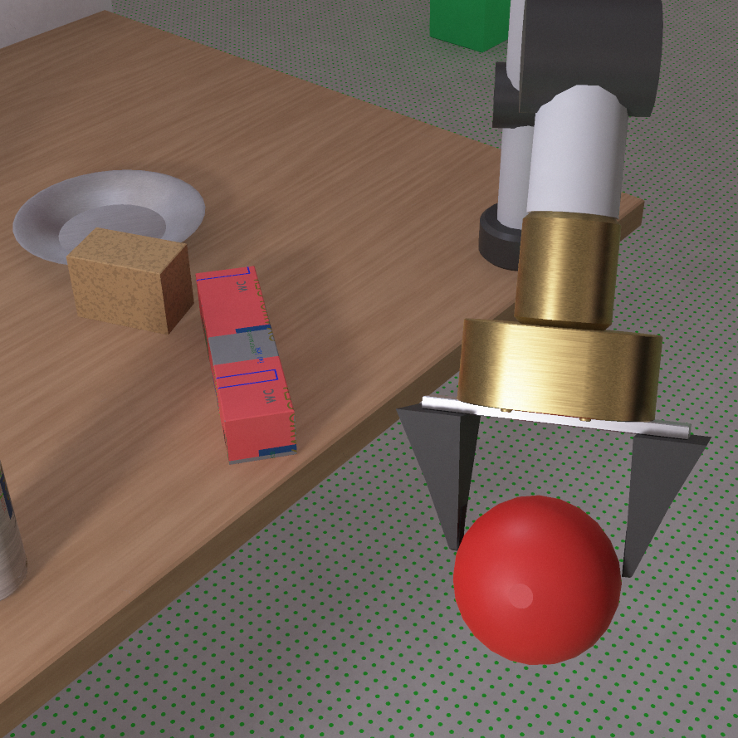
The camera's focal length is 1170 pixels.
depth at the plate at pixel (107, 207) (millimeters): 1078
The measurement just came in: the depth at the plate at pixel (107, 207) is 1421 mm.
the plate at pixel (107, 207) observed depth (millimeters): 1421
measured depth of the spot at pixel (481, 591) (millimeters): 656
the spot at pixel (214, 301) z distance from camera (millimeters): 1176
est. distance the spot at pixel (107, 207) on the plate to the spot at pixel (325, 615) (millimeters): 906
